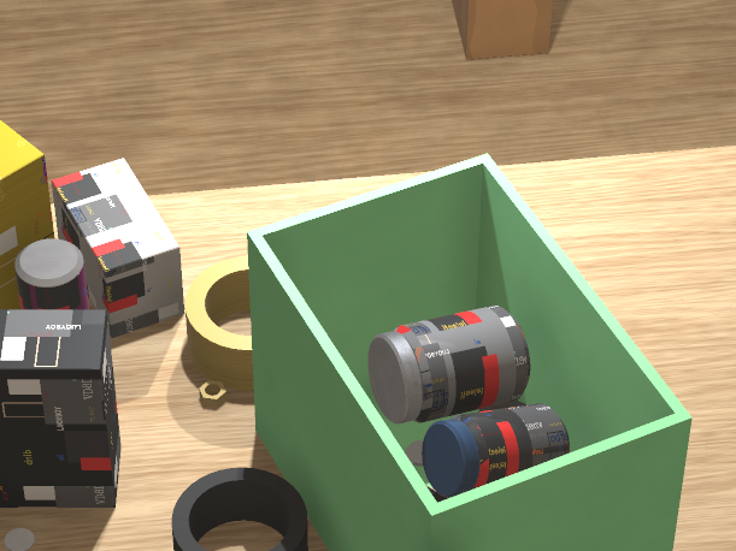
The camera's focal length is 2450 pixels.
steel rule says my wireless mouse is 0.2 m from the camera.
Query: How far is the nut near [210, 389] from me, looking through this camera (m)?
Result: About 2 m.
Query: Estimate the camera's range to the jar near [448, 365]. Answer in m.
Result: About 1.8 m.
